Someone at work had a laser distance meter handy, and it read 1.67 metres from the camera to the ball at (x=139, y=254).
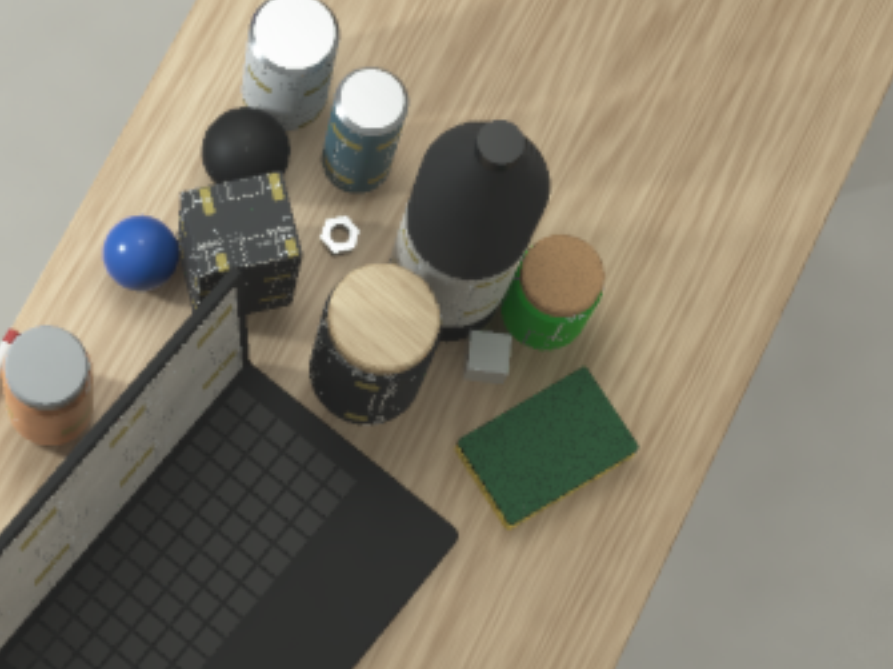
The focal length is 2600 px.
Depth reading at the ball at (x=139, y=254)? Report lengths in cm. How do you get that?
Distance from the camera = 167.0 cm (your figure)
So the depth is 167.0 cm.
